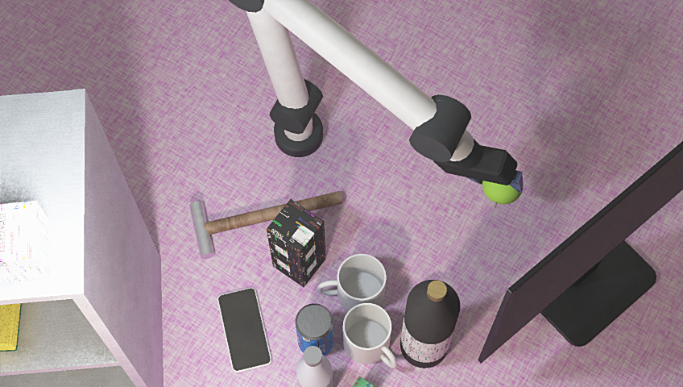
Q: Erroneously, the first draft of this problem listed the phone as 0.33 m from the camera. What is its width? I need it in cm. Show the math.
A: Depth ≈ 199.5 cm
Edges: (225, 334), (263, 325)
Size in the image = √((263 - 225)² + (334 - 325)²) = 39 px
Focal length ≈ 1090 px
Real size = depth × size in the image / focal length = 199.5 × 39 / 1090 = 7.1 cm
